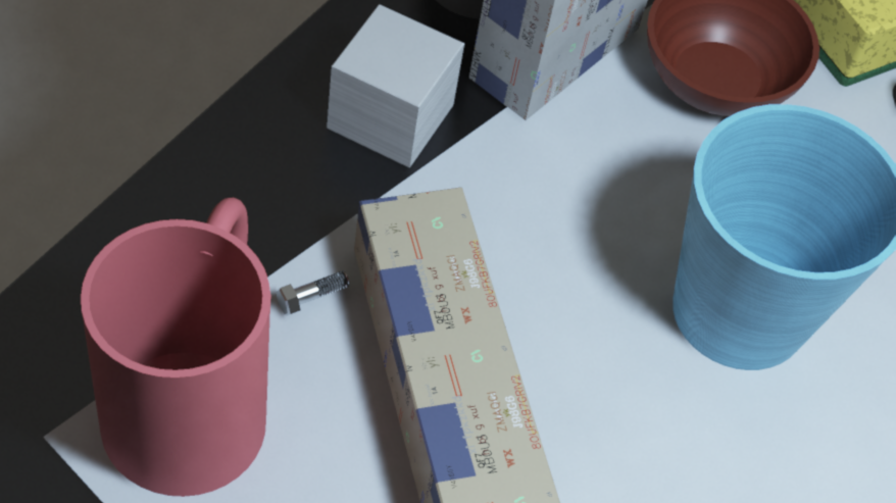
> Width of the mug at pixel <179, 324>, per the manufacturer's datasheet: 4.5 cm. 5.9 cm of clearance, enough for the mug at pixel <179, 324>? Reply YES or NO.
YES
